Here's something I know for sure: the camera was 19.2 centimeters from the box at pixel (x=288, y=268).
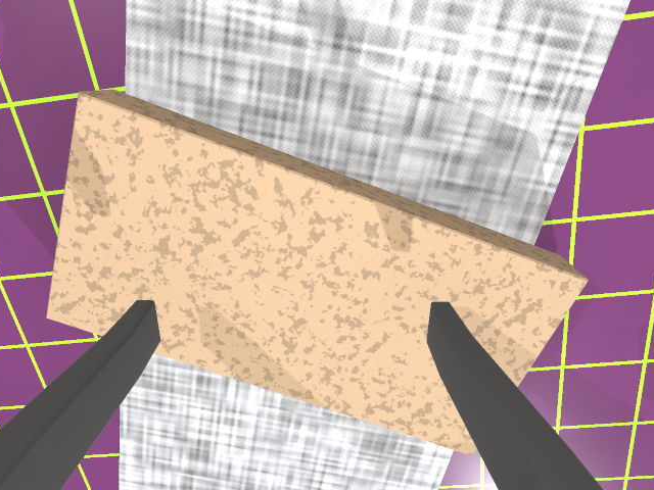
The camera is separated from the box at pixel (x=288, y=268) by 19.2 centimeters.
